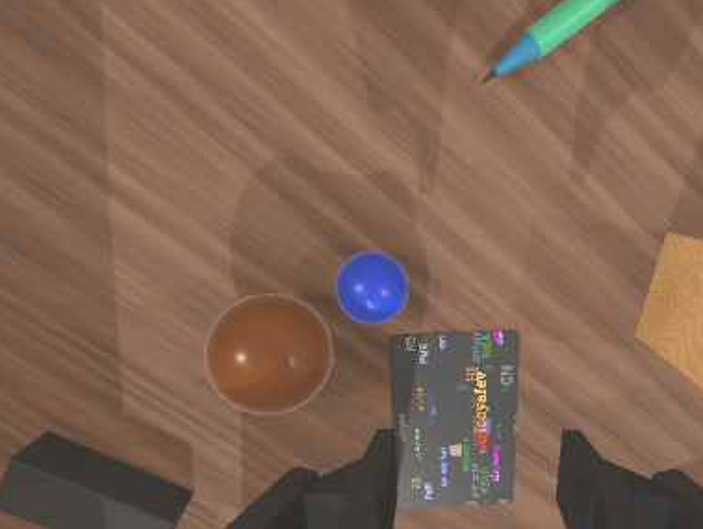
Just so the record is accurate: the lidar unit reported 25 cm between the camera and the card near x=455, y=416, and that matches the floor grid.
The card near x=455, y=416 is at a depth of 25 cm.
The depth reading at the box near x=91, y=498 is 26 cm.
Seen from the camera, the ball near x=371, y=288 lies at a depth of 20.7 cm.
